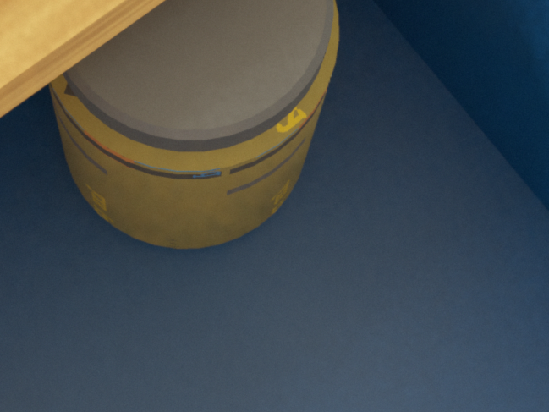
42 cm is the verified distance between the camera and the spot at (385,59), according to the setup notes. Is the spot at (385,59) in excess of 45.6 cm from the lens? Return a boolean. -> False
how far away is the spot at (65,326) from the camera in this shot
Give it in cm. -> 40 cm.
